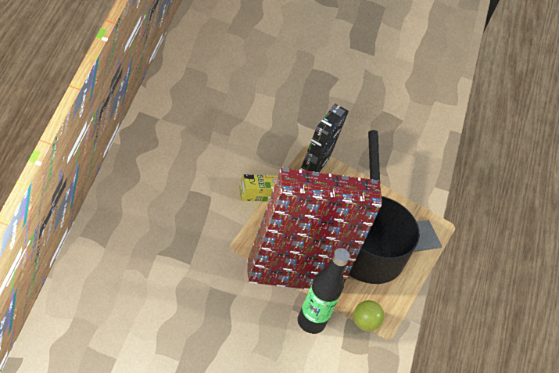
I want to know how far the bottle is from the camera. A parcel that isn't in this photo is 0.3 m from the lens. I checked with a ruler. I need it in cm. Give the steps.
True size ≈ 5.8 cm
Endpoints: (312, 284), (339, 296)
Size in pixels = √((339 − 312)² + (296 − 284)²) = 30 px
Focal length ≈ 1260 px
Distance = focal length × true size ÷ size in pixels = 1260 × 5.8 ÷ 30 = 243.6 cm
